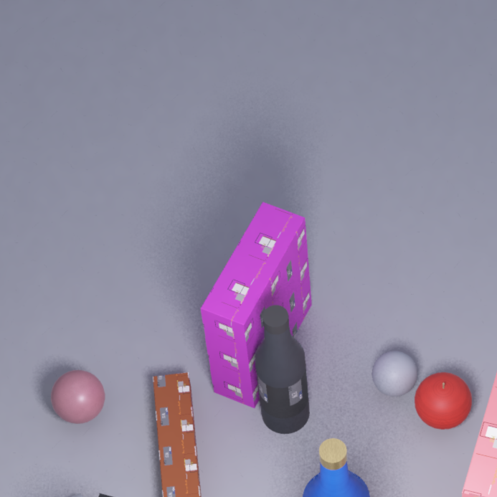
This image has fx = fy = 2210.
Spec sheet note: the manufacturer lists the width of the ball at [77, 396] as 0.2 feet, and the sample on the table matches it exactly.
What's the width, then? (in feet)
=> 0.2 feet
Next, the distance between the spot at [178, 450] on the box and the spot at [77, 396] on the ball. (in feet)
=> 0.4 feet
